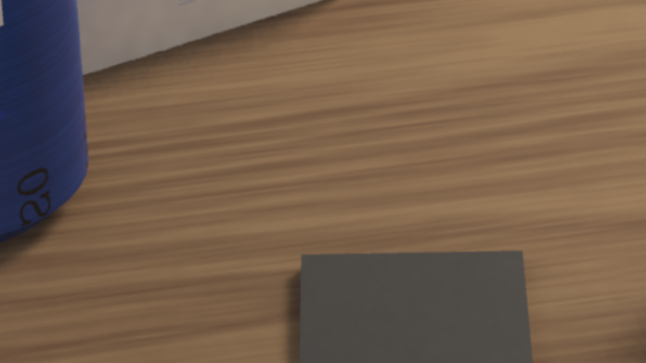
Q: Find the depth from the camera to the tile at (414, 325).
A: 66.5 cm
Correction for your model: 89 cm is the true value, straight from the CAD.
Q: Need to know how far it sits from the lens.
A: 89 cm
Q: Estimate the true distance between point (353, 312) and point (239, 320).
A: 3.3 cm
